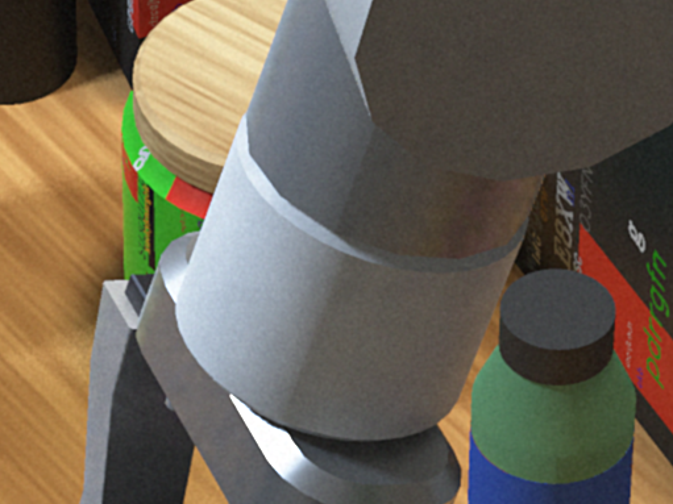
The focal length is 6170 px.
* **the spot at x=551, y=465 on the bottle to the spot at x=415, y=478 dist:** 35.3 centimeters
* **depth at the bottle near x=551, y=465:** 160.6 centimeters
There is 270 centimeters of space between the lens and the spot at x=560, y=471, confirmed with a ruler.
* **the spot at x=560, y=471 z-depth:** 270 centimeters
